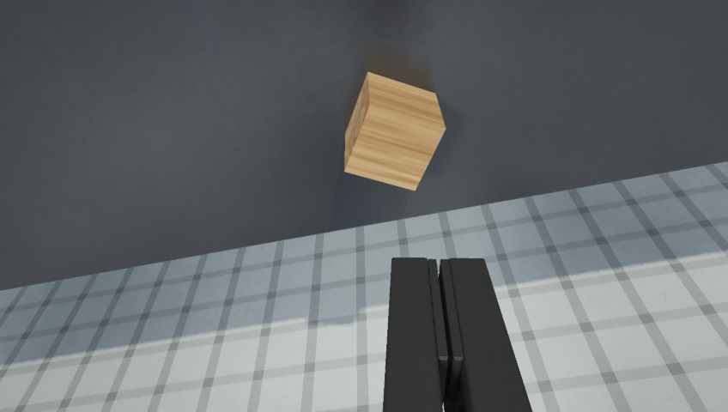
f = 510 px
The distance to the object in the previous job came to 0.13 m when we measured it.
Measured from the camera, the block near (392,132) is 0.13 m away.
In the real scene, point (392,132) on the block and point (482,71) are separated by 0.04 m, point to point.
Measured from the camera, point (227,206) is 0.18 m away.
